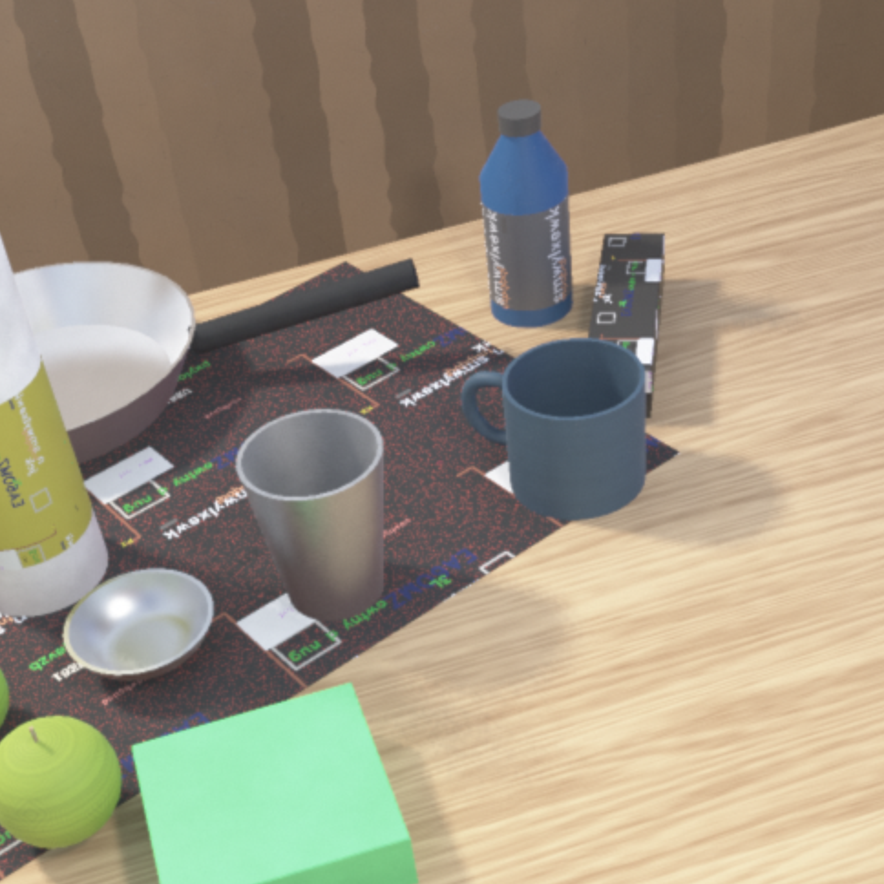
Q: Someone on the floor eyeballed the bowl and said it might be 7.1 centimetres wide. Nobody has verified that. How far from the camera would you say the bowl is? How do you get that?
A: Actual span ≈ 9.0 cm
Edge pixels: (74, 658), (208, 591)
Span in the image = √((208 - 74)² + (658 - 591)²) = 150 px
Focal length ≈ 1470 px
Distance = focal length × actual span / span in the image = 1470 × 9.0 / 150 = 88.2 cm
